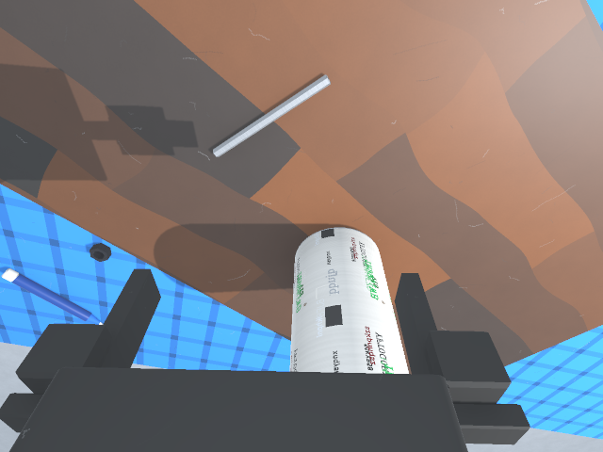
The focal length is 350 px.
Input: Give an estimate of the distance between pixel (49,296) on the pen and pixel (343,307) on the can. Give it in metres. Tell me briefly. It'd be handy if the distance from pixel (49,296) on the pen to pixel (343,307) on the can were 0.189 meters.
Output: Looks like 0.264 meters.
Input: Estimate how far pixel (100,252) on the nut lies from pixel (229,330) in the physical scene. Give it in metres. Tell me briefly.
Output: About 0.135 meters apart.
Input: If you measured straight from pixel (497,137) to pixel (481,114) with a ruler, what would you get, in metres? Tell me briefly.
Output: ~0.02 meters
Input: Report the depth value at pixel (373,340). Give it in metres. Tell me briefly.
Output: About 0.179 meters from the camera.
